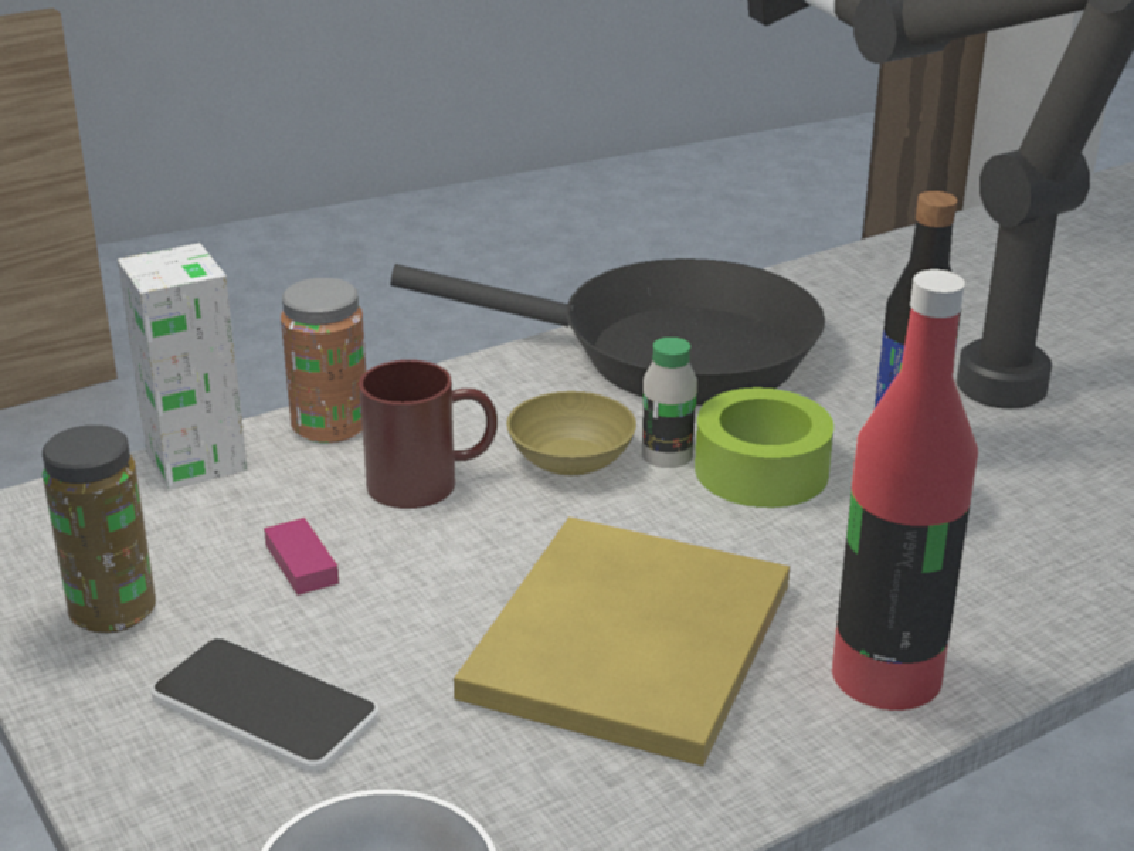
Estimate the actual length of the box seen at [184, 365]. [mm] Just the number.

191

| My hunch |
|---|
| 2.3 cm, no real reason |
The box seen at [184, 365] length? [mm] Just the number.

191

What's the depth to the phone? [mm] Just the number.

1083

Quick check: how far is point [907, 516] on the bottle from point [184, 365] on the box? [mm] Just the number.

587

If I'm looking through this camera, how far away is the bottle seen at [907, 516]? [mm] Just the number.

1014

